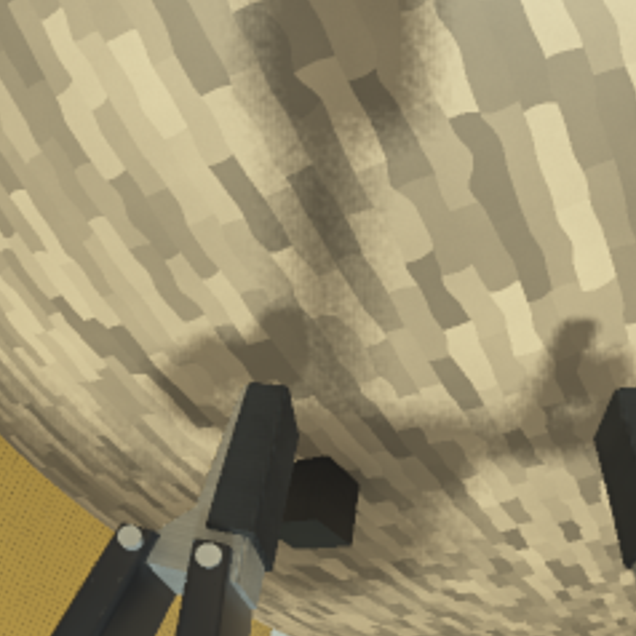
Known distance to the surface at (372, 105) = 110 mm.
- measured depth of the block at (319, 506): 189 mm
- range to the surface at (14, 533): 545 mm
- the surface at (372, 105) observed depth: 110 mm
